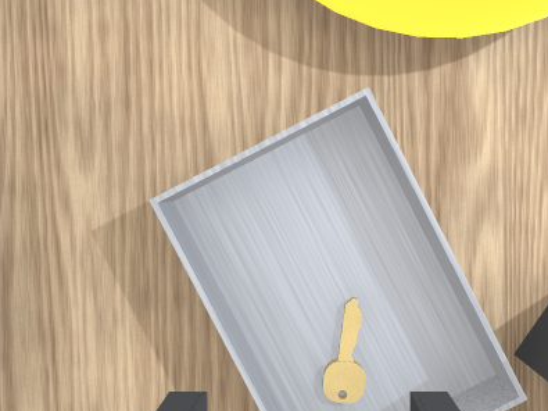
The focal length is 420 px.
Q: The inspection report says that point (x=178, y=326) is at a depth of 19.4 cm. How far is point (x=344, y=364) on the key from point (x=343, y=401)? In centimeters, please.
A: The distance from point (x=344, y=364) on the key to point (x=343, y=401) is 1.6 cm.
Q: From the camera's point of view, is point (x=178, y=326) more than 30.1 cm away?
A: No
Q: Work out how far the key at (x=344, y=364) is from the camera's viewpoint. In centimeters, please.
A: The distance from the camera to the key at (x=344, y=364) is 18.3 cm.
